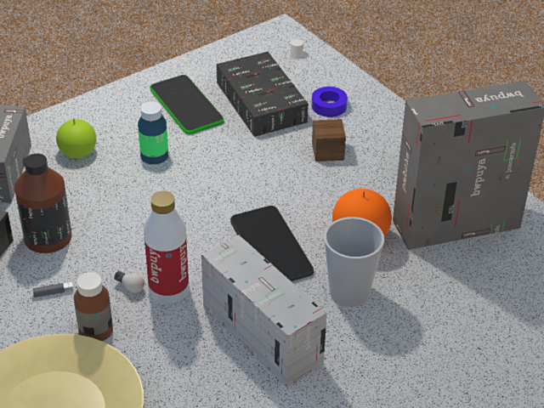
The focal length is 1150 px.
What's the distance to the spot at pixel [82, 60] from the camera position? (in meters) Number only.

3.09

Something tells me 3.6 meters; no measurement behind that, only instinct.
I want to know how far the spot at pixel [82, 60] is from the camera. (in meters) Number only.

3.09

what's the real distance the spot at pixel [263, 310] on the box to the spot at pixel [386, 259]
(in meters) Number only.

0.27

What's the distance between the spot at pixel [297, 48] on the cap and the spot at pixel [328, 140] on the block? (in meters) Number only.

0.27

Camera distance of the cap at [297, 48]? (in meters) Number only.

1.94

